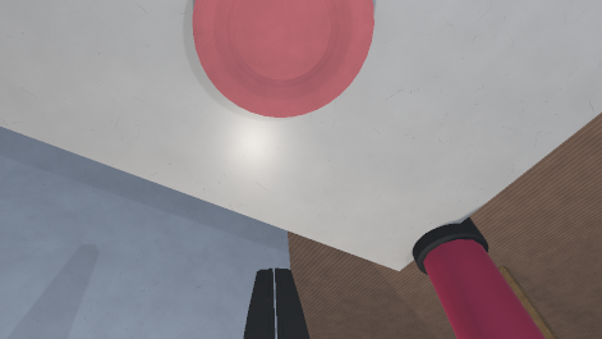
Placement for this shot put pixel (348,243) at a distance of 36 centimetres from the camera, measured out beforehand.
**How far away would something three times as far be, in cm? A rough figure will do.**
It works out to 108 centimetres.

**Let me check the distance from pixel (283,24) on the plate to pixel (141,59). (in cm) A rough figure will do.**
Straight line: 10 centimetres.

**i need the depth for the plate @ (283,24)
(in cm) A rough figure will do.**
21 centimetres.

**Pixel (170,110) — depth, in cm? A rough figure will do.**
It's 24 centimetres away.

